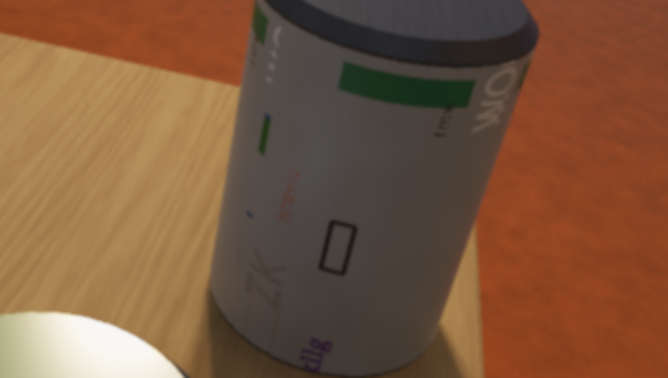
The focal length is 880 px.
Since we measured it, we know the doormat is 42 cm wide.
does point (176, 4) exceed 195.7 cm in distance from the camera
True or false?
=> true
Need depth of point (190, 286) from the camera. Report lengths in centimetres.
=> 28.3 cm
